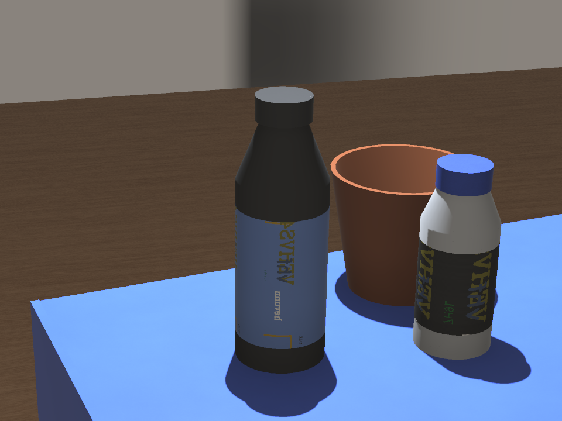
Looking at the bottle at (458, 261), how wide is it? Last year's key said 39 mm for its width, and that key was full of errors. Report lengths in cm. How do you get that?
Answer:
Depth ~ 65.0 cm
Edge pixels: (418, 253), (497, 259)
Span in the image = sqrt((497 - 418)**2 + (259 - 253)**2) = 79 px
Focal length ~ 1210 px
True span = depth * span in the image / focal length = 65.0 * 79 / 1210 = 4.2 cm
